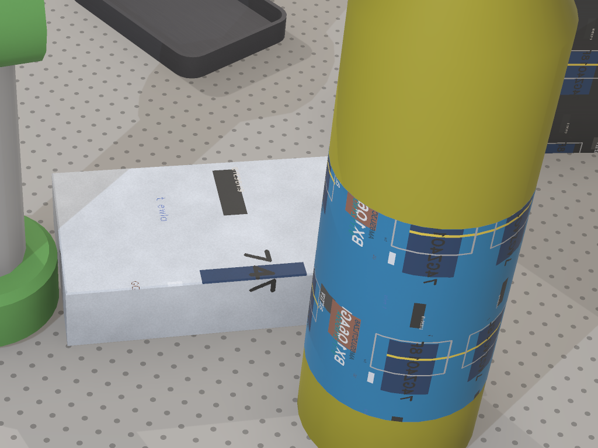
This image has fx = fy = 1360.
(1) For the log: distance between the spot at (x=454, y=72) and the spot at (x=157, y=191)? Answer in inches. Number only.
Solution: 10.7
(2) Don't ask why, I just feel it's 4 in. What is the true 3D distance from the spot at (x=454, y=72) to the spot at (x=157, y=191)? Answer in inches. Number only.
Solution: 10.7
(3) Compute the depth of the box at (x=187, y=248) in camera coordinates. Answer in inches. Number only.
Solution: 27.2
